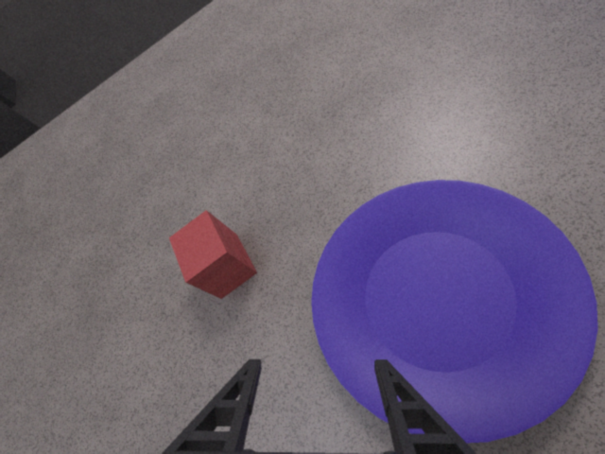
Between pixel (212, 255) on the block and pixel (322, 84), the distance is 23.5 cm.
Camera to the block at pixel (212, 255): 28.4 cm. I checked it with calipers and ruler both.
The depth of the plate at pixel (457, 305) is 24.8 cm.
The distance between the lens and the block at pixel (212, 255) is 28.4 cm.
